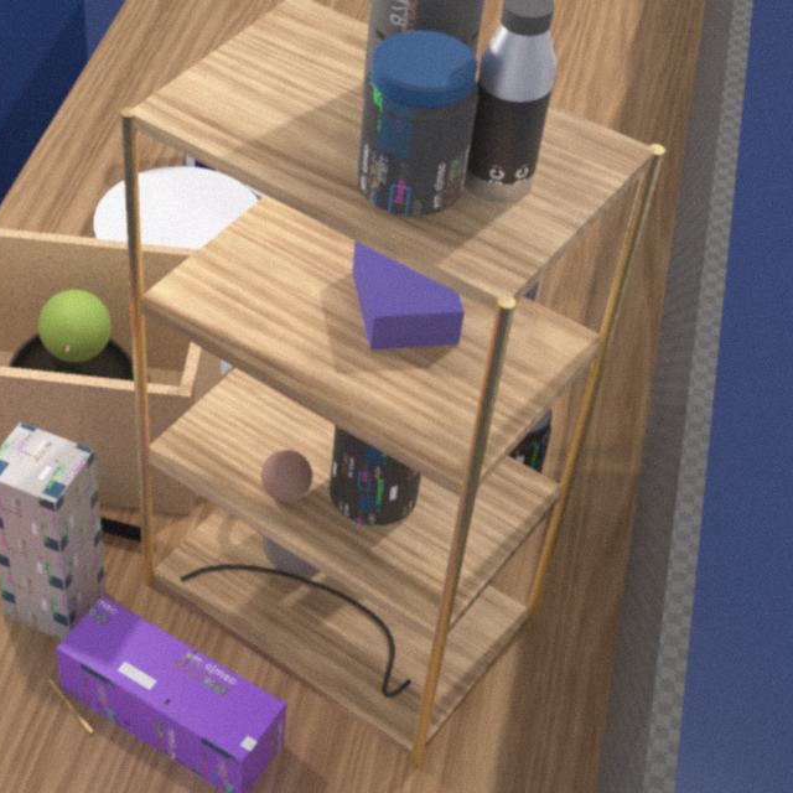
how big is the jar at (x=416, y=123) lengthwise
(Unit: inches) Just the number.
4.5
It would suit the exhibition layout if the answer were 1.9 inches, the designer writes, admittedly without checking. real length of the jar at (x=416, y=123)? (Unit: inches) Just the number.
4.5
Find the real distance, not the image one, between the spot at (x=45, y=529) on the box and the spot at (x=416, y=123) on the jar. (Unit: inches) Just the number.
20.9
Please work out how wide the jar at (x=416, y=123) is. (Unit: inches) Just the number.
2.6
